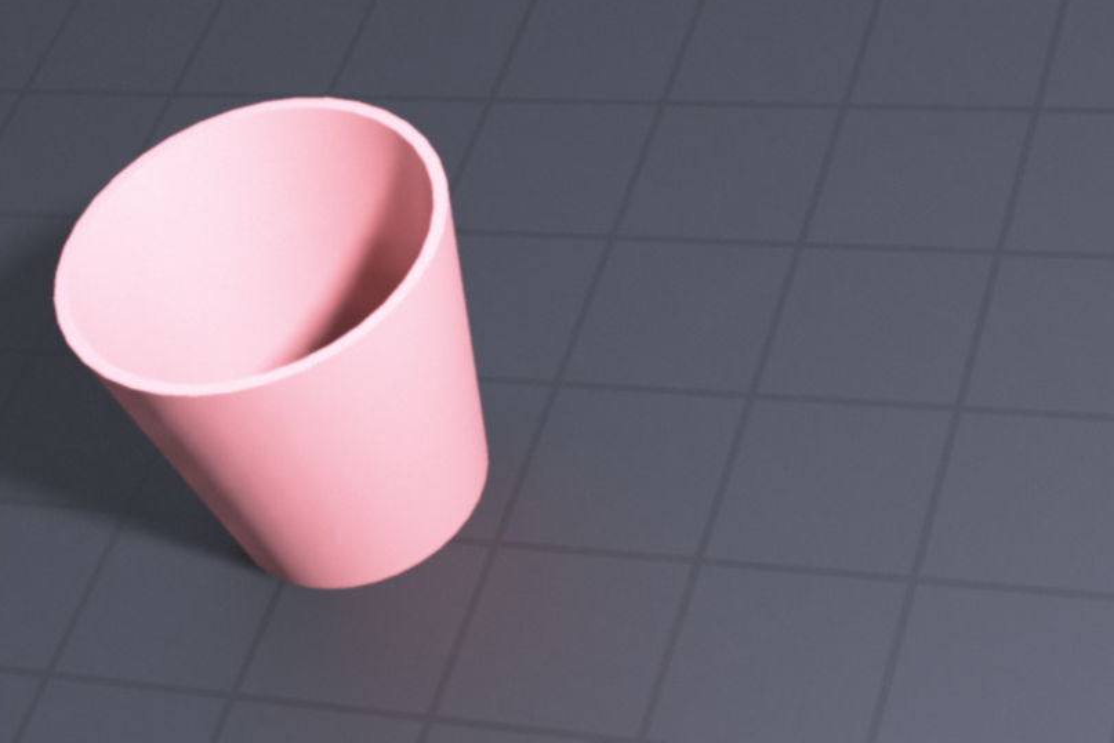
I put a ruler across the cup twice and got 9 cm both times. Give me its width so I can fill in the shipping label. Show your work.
Actual size = 9.0 cm, as given
Answer: 9.0 cm
